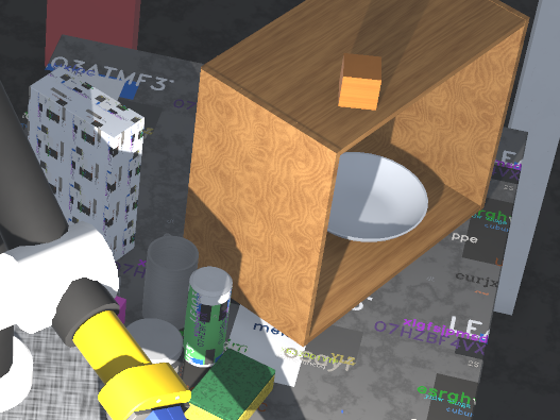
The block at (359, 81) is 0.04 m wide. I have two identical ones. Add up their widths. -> 0.08 m
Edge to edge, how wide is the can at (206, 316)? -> 0.04 m
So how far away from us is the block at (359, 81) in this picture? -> 2.05 m
